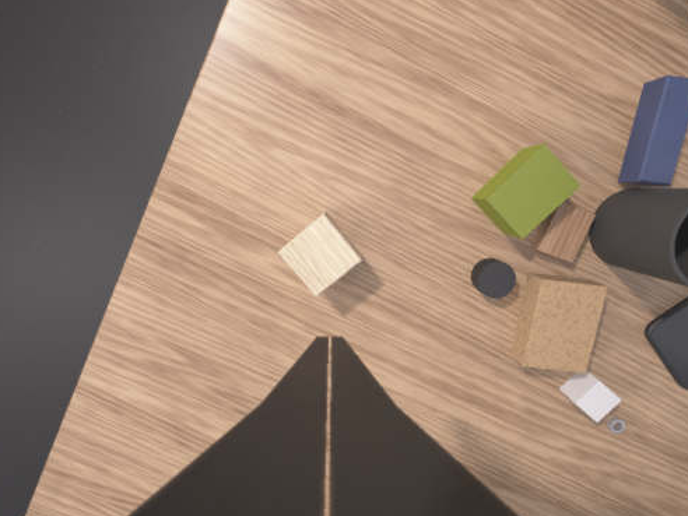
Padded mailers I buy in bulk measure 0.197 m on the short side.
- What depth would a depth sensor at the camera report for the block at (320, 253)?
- About 0.325 m from the camera.
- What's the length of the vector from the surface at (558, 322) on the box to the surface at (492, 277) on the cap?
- Straight line: 0.065 m.
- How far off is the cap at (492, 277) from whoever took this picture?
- The camera is 0.353 m from the cap at (492, 277).
